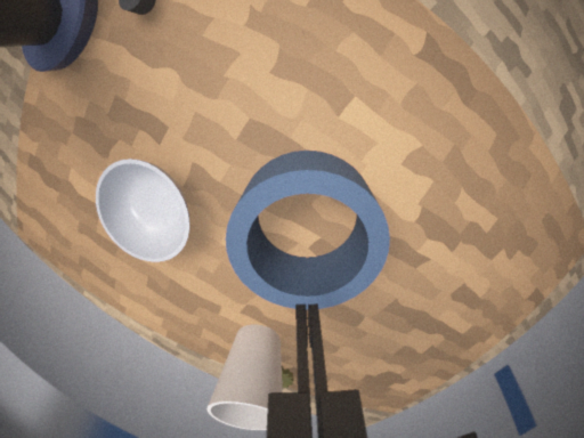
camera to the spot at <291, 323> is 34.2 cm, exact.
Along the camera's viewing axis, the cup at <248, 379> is 26.2 cm out.
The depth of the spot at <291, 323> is 34.2 cm.
